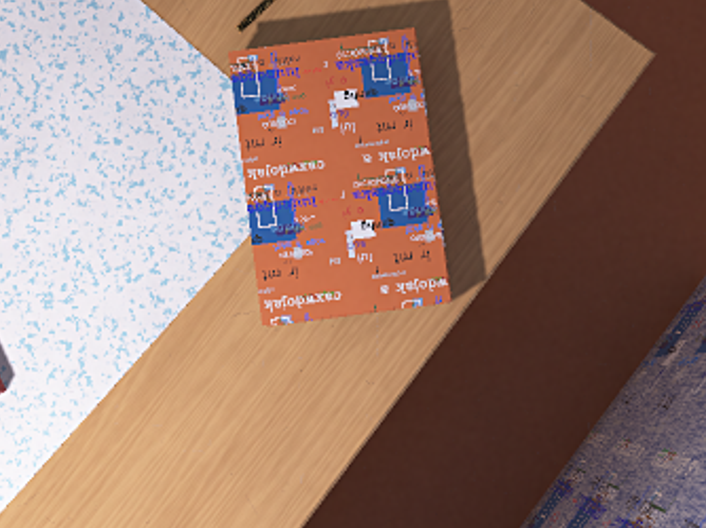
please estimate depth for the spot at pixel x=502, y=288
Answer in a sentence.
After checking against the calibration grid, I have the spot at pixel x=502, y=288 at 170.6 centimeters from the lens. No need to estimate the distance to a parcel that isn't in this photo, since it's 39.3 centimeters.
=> Relative to the camera, the spot at pixel x=502, y=288 sits at a depth of 170.6 centimeters.
